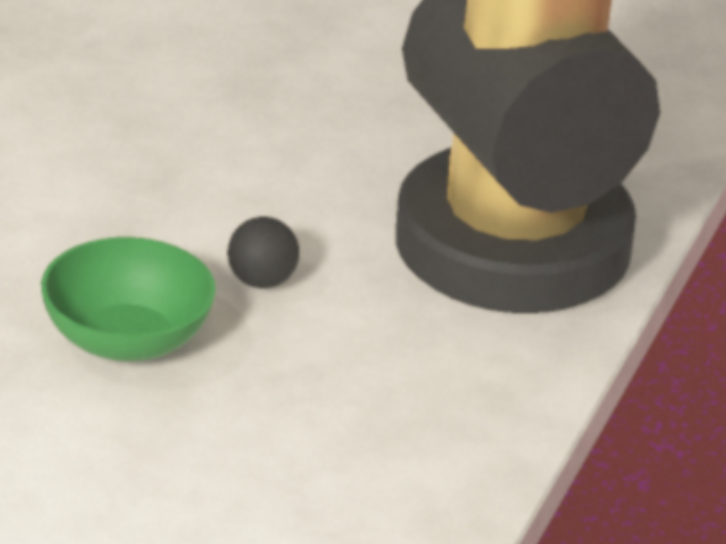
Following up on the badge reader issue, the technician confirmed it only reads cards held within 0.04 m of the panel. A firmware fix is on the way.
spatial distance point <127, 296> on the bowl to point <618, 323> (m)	0.29
